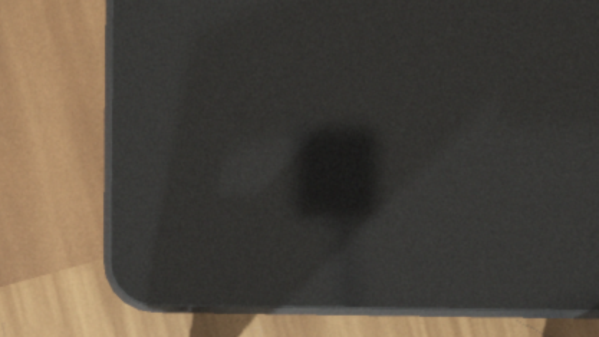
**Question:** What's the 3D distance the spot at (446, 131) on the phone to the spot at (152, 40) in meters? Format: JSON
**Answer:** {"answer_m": 0.057}

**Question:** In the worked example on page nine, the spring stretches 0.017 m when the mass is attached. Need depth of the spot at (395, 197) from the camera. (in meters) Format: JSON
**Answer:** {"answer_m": 0.135}

